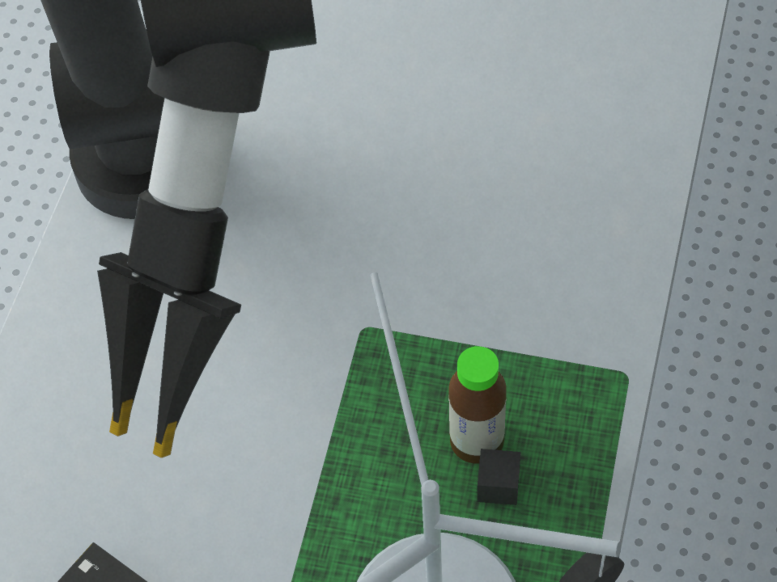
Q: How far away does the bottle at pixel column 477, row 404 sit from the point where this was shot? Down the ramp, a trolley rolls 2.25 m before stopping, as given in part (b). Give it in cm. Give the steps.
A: True size: about 4.1 cm
Opposite edges: (449, 404), (505, 404)
Size in pixels = 505 - 449 = 56 px
Focal length: about 1640 px
Distance = focal length * true size / size in pixels = 1640 * 4.1 / 56 = 120.1 cm
